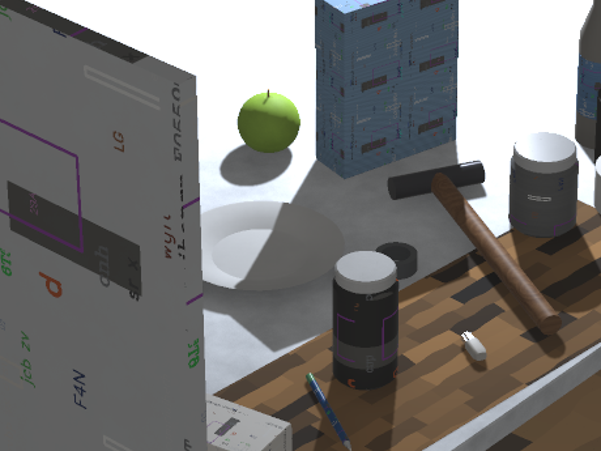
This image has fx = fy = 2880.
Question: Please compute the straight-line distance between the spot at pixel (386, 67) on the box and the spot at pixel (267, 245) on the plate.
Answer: 26 cm

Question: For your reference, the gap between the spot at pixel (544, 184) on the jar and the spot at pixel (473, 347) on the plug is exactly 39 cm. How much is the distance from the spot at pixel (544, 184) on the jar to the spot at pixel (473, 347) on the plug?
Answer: 39 cm

